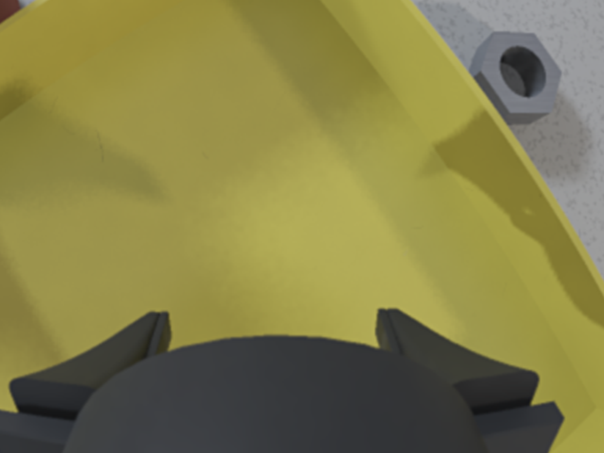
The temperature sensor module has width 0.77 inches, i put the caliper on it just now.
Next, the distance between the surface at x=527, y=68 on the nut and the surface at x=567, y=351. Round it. 4 inches
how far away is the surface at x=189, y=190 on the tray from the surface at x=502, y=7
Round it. 6 inches
